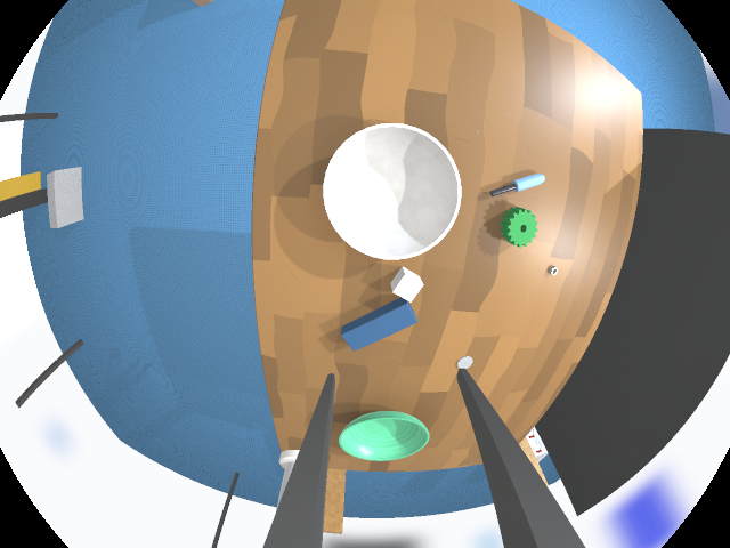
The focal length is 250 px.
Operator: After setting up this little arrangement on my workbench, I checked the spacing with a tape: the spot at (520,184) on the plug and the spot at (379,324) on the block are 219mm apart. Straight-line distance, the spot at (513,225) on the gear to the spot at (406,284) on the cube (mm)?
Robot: 133
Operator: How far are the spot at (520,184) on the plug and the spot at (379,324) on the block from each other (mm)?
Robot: 219
